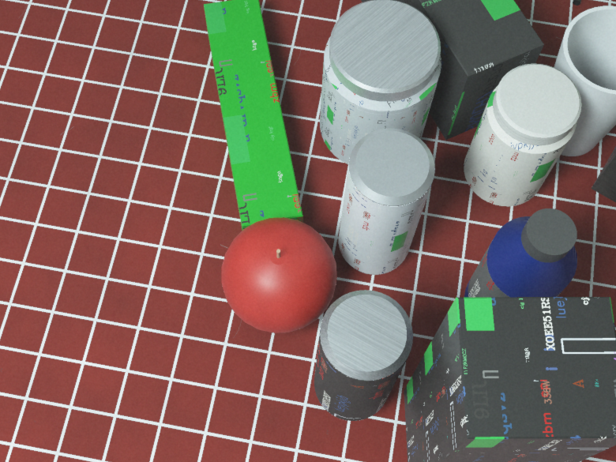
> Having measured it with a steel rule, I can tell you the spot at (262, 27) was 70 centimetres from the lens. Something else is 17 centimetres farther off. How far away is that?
87 centimetres
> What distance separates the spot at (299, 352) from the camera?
approx. 64.1 centimetres
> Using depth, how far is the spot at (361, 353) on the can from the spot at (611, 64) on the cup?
approx. 31.9 centimetres
